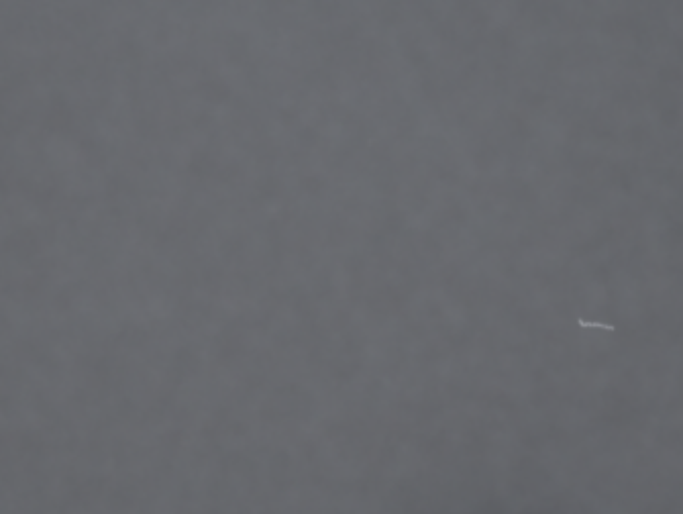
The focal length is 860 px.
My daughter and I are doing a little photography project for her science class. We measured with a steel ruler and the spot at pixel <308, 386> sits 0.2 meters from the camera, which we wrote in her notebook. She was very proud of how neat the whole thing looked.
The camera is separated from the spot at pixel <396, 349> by 0.2 meters.
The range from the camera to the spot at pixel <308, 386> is 0.2 meters.
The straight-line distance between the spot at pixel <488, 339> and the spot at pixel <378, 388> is 0.03 meters.
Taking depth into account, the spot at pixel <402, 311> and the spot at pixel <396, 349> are 0.01 meters apart.
